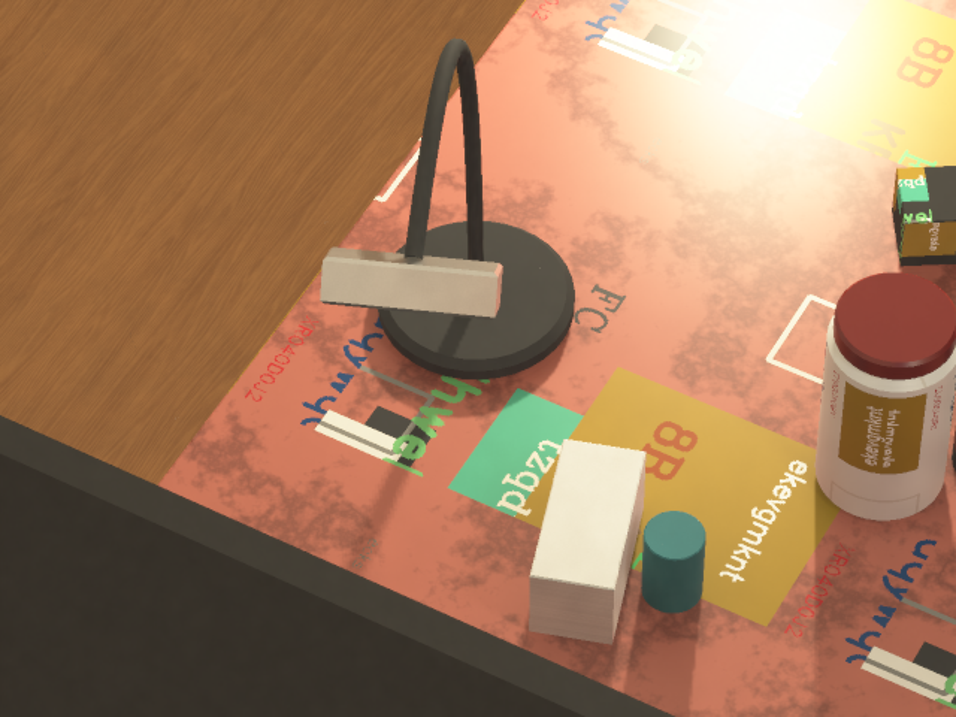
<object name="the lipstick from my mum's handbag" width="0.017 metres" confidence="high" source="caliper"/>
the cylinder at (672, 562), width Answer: 0.03 metres
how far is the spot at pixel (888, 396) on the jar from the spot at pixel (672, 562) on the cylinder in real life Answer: 0.15 metres
